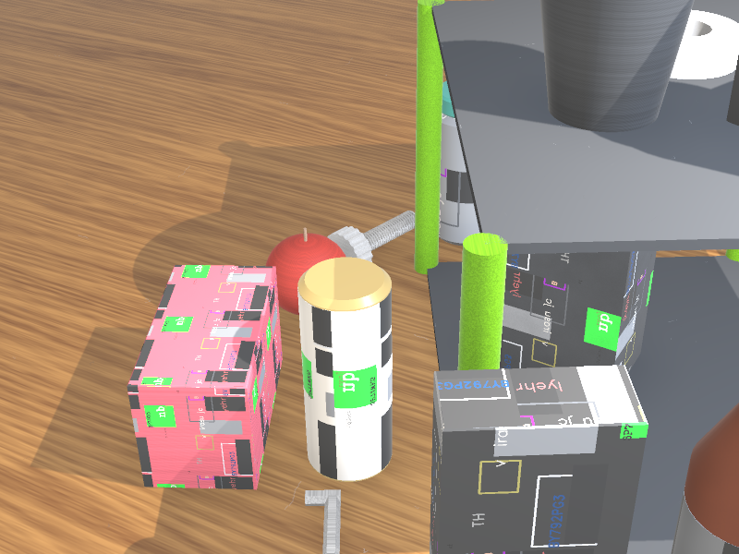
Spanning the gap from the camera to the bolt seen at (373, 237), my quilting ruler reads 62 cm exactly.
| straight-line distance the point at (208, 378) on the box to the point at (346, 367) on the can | 6 cm |
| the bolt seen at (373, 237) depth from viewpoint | 62 cm |
